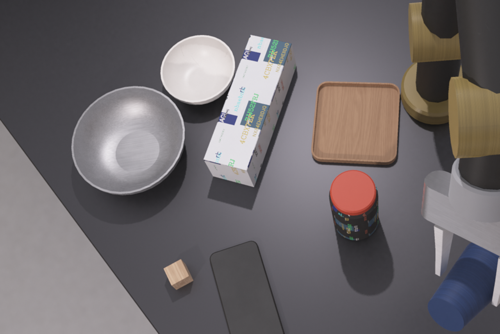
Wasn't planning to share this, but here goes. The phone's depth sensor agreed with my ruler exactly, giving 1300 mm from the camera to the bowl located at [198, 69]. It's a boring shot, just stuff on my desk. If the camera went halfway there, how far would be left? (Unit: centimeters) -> 65 cm
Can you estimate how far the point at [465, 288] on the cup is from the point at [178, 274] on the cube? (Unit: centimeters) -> 43.9 cm
